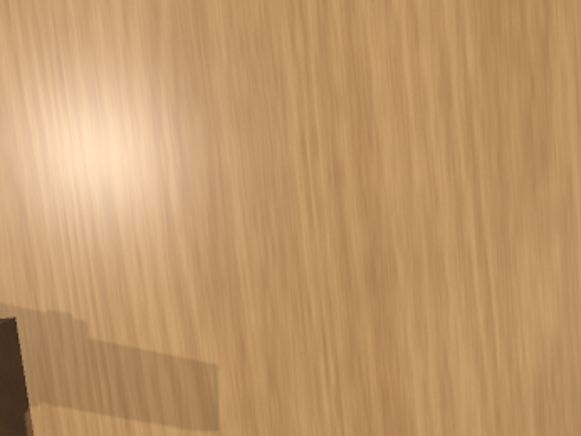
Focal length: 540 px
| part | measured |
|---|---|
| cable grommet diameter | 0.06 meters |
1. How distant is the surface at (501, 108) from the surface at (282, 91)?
approx. 0.068 meters
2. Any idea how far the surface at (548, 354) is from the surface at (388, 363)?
approx. 0.052 meters
